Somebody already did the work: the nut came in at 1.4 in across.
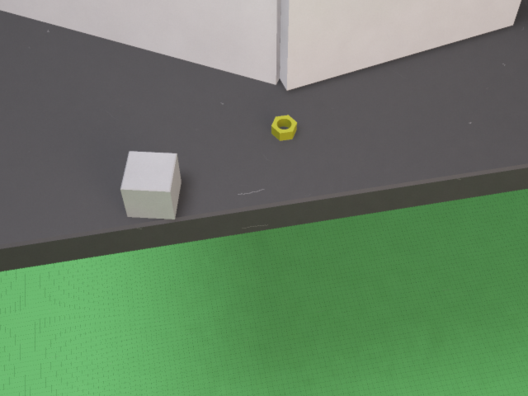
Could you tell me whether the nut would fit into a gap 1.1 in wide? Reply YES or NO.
NO
